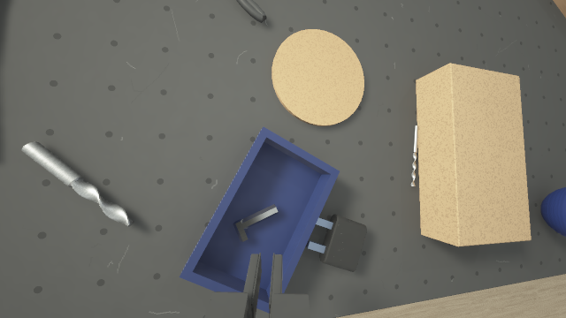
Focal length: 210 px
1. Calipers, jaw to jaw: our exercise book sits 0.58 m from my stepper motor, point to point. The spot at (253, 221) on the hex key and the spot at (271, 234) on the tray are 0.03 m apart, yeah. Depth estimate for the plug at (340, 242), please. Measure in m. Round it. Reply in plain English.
It's 0.24 m away.
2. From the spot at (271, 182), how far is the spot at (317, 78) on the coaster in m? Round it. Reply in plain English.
0.14 m
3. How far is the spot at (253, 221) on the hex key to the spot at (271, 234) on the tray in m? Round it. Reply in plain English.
Straight line: 0.03 m.
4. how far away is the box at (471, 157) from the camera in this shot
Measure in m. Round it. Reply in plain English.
It's 0.25 m away.
